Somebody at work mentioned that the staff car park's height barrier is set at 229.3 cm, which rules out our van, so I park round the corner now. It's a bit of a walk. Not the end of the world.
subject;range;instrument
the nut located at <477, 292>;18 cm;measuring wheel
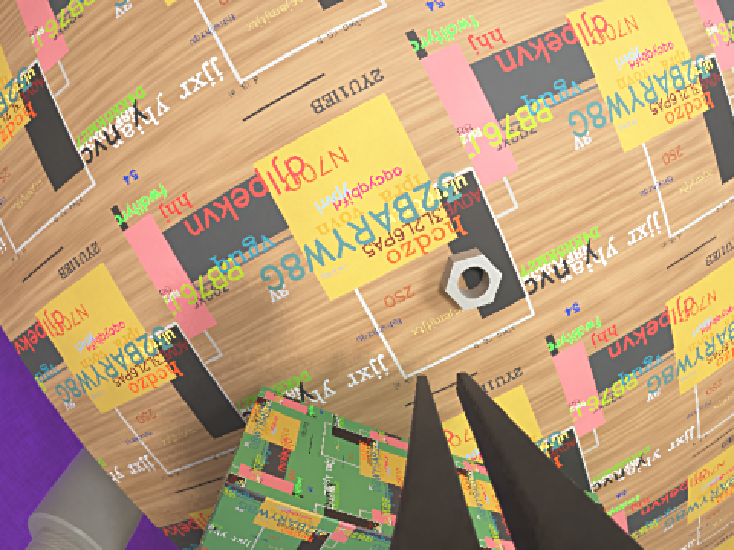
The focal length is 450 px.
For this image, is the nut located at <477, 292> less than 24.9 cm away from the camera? Yes.
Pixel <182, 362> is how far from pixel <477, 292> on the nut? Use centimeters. 13.7 cm
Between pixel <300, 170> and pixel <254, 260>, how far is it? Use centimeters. Straight line: 4.2 cm.
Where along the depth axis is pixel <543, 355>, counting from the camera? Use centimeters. Depth: 19.6 cm.
